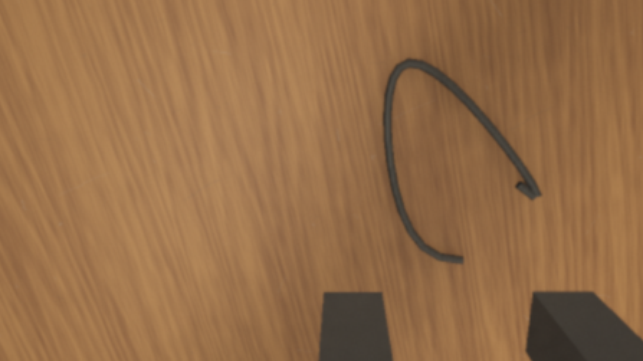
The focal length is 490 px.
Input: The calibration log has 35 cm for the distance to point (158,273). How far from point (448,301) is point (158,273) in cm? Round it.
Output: Approx. 21 cm
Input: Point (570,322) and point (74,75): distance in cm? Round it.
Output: Approx. 32 cm
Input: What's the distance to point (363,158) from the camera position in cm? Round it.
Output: Approx. 32 cm
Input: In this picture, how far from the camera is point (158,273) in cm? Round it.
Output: 35 cm
